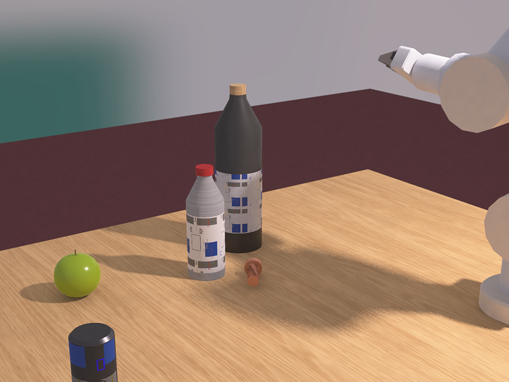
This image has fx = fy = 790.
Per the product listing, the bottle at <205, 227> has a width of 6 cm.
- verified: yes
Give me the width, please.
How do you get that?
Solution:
Real size = 6.0 cm (from the question)
No estimate is needed, so the answer is 6.0 cm.
